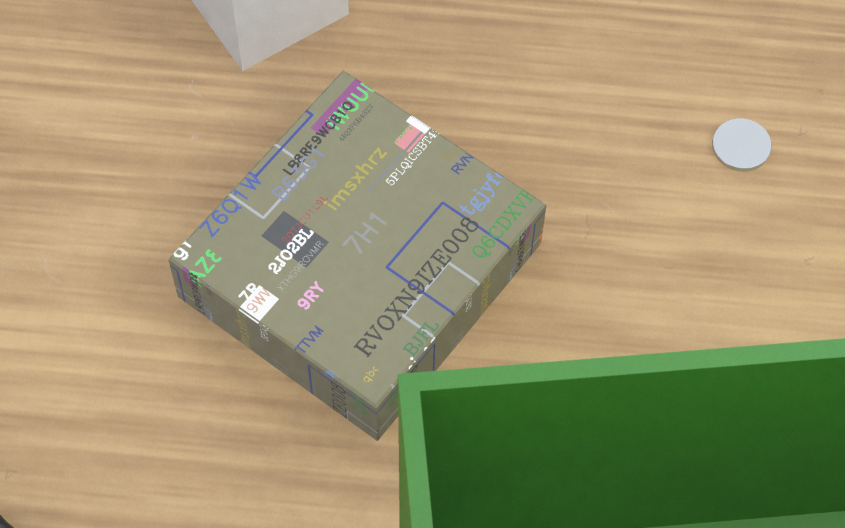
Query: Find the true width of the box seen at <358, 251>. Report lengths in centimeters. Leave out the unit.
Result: 8.2
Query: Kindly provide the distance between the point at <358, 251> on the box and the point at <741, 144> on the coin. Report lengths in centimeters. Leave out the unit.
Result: 13.5
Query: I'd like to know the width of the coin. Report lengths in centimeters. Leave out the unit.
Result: 1.9
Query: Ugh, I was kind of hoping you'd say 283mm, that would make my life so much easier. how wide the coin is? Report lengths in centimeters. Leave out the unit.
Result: 1.9
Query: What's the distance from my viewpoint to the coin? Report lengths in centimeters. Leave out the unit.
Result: 60.5
